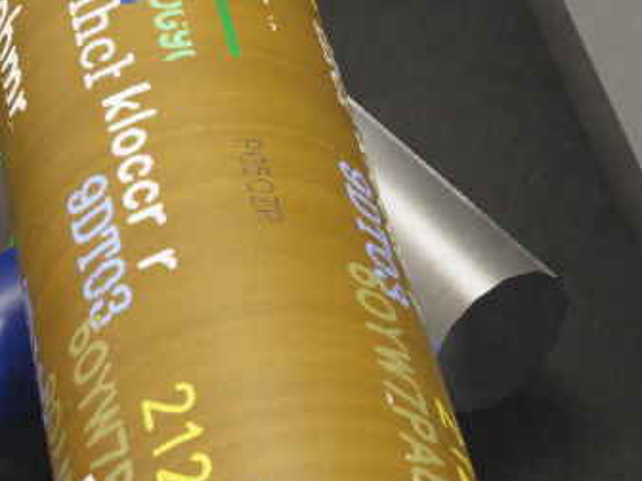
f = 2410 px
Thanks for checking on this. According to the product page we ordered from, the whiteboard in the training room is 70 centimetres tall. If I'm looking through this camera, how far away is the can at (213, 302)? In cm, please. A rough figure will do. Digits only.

30

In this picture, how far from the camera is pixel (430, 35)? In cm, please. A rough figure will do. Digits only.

47

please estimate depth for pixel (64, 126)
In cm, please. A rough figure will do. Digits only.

34

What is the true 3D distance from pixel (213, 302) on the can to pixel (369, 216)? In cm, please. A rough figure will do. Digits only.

3

